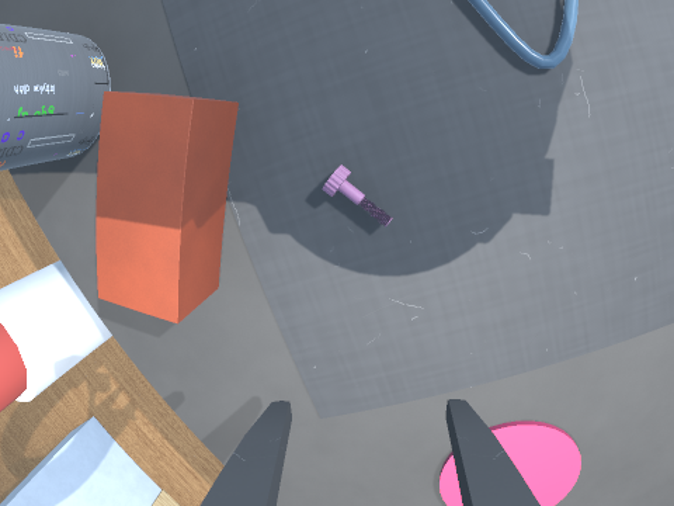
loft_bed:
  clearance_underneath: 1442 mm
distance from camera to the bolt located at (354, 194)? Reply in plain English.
Around 196 mm.
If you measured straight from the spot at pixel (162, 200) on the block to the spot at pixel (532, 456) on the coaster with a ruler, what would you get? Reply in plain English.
Close to 246 mm.
